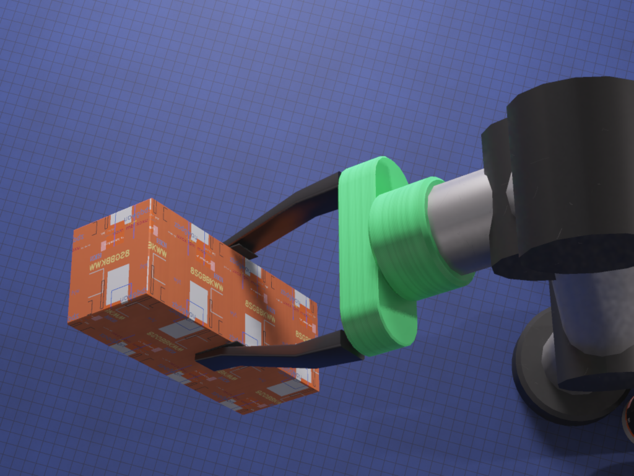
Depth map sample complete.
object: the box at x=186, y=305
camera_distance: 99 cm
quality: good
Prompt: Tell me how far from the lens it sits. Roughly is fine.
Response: 99 cm.

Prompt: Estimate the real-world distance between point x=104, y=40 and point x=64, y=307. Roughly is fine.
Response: 26 cm.

